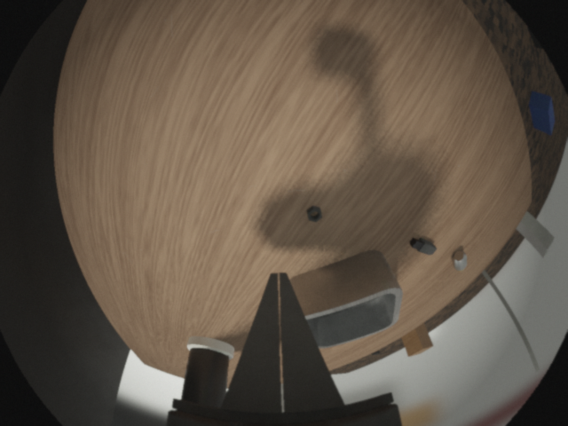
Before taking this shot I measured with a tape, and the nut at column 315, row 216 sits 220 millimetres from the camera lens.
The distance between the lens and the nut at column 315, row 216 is 220 millimetres.
